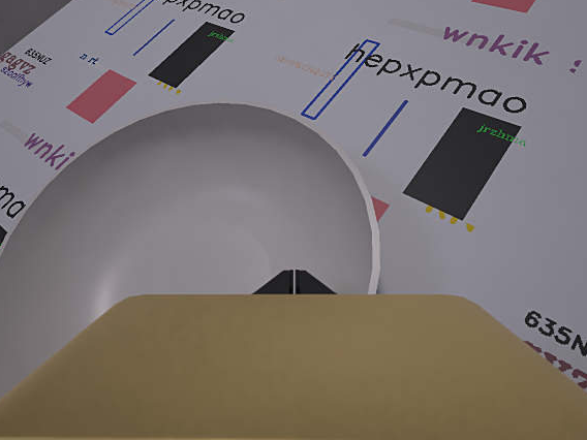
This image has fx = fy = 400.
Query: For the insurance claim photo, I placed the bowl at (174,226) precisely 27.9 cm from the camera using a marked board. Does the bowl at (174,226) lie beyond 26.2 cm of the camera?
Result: Yes
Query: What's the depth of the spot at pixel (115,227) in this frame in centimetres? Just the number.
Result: 27.5
